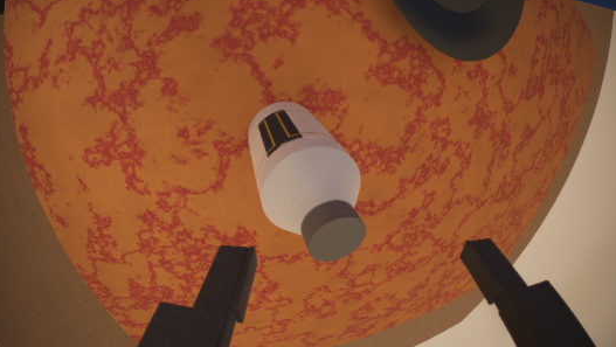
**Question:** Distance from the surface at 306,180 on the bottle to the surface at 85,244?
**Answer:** Roughly 290 millimetres in a straight line.

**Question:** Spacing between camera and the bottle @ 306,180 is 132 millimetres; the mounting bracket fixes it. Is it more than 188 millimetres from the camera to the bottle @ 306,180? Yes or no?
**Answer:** no

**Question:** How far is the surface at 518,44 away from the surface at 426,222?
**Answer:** 325 millimetres

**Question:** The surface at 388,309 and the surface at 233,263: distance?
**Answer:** 585 millimetres

